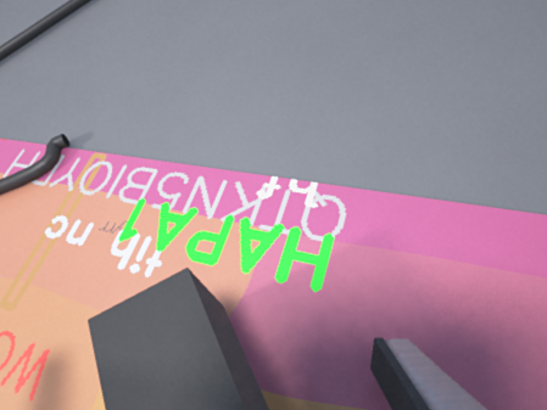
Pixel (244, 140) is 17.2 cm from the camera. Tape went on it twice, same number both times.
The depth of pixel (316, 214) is 14.3 cm.
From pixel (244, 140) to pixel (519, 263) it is 11.5 cm.
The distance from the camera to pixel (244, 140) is 17.2 cm.
